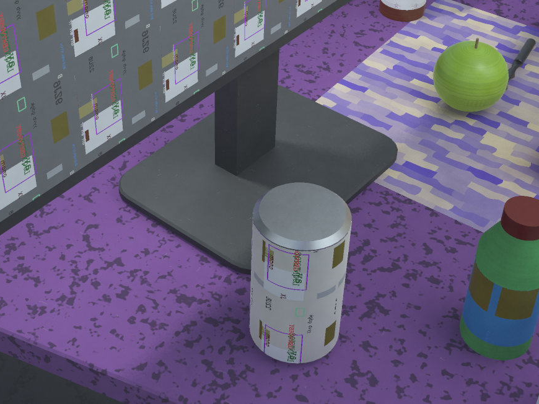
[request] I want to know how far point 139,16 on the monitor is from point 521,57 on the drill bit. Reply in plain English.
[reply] Just about 51.1cm.
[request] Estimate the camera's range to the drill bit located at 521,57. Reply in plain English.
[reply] Somewhere near 97.4cm.
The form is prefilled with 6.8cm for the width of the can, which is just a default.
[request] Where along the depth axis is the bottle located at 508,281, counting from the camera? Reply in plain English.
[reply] Roughly 63.4cm from the viewpoint.
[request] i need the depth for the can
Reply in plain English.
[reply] About 61.8cm.
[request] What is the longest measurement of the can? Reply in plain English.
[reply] About 13.2cm.
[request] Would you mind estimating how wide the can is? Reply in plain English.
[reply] roughly 6.4cm
